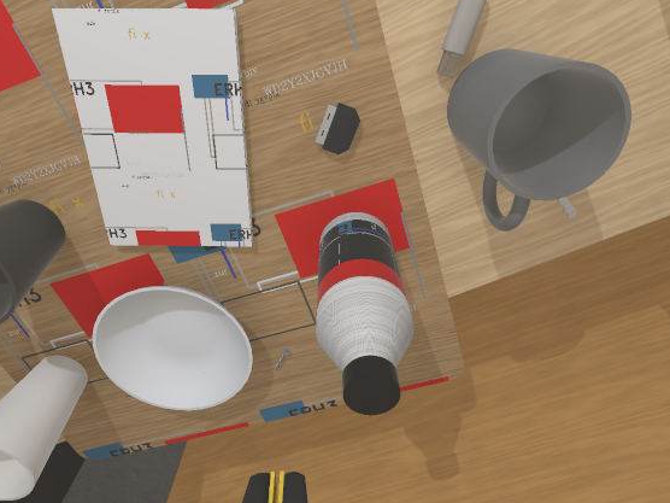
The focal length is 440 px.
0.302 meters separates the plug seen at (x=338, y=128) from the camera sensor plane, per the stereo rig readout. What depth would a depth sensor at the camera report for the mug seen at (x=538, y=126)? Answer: 0.31 meters
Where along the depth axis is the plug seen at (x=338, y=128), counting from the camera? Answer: 0.302 meters
